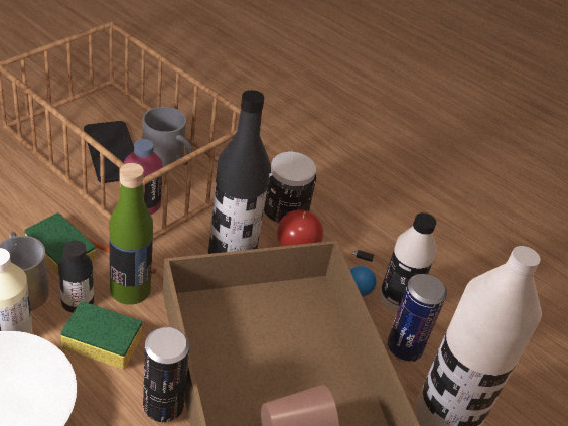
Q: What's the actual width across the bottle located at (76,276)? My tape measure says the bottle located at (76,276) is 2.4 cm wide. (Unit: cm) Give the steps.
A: Real size = 2.4 cm (your figure)
Answer: 2.4 cm
